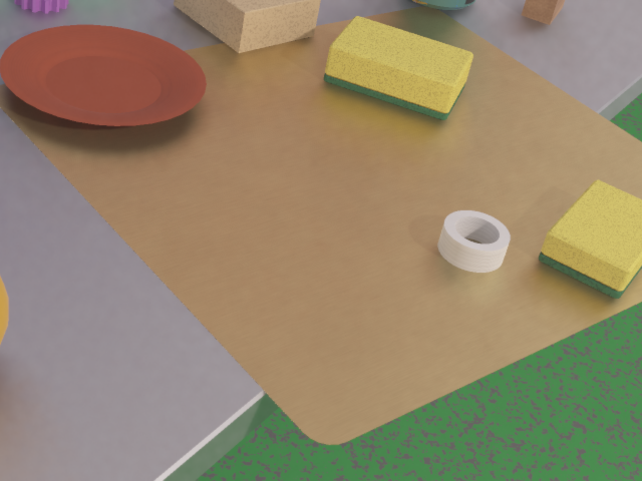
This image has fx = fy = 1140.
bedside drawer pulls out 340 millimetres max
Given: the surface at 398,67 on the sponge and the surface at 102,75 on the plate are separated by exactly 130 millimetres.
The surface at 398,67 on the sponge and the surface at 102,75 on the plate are 130 millimetres apart.
